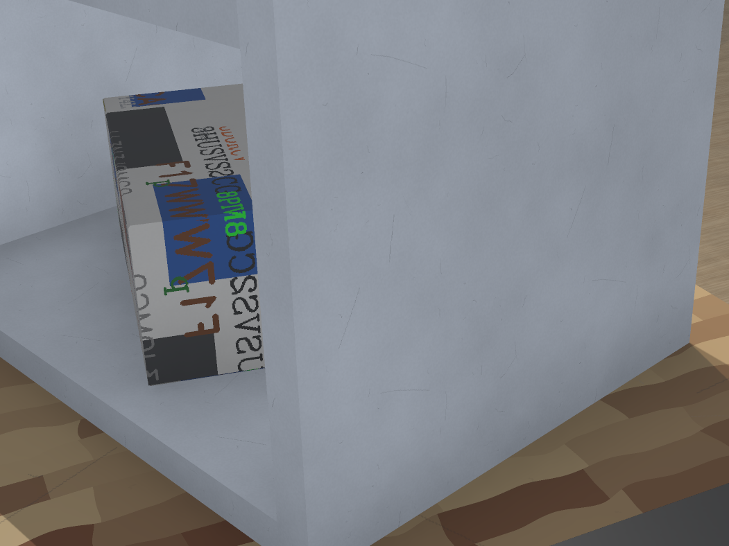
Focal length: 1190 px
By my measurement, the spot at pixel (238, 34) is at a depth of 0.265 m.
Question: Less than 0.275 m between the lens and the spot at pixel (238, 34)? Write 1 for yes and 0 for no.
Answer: 1

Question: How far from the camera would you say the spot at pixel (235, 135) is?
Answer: 0.439 m

